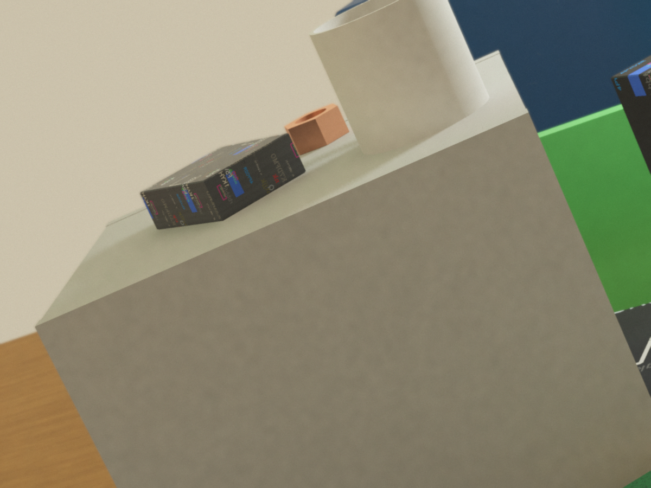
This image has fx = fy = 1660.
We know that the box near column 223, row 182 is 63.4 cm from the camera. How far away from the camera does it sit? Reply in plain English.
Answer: 63.4 cm, as you mentioned.
